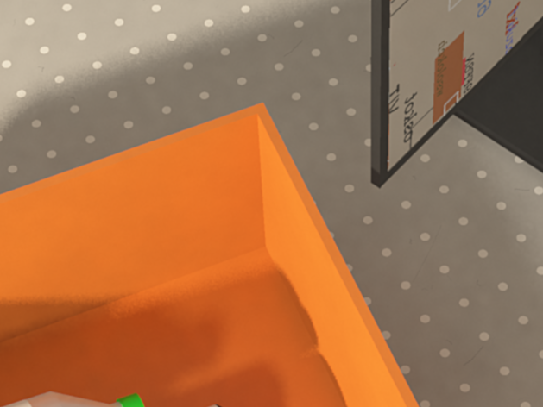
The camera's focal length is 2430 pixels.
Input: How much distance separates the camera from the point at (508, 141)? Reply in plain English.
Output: The point at (508, 141) has a depth from the camera of 183cm.
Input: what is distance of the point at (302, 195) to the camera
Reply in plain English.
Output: The depth at the point at (302, 195) is 162cm.
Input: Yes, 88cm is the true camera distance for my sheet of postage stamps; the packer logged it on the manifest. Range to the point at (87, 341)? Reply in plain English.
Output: Relative to the camera, the point at (87, 341) sits at a depth of 175cm.
